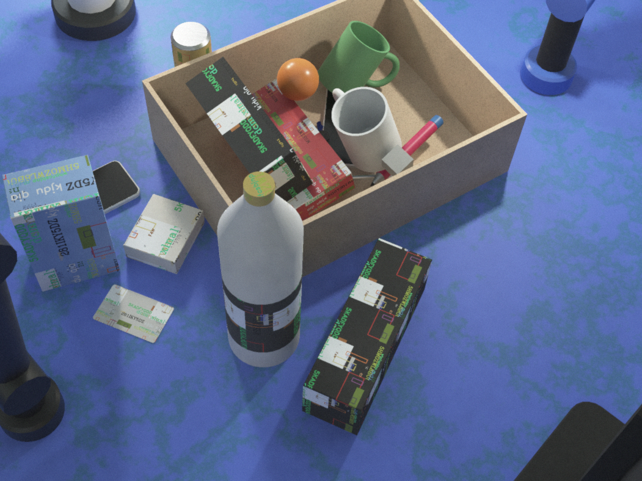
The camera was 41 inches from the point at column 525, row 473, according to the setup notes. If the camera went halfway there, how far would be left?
20.5 inches.
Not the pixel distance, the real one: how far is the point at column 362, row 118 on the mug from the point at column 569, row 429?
18.9 inches.
